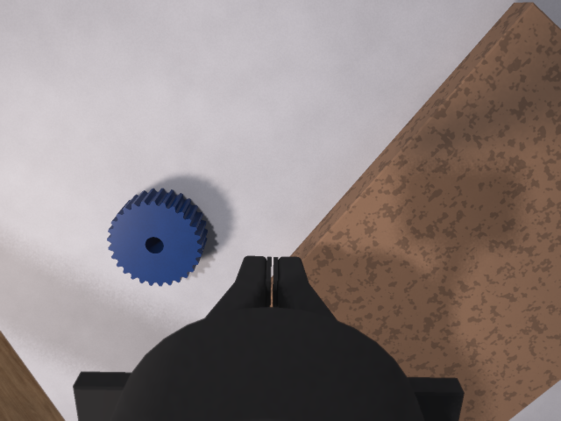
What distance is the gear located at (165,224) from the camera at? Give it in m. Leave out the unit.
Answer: 0.255
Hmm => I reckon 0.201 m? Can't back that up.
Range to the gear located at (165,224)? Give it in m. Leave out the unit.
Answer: 0.255
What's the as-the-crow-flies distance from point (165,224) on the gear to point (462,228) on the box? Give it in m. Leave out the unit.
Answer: 0.151
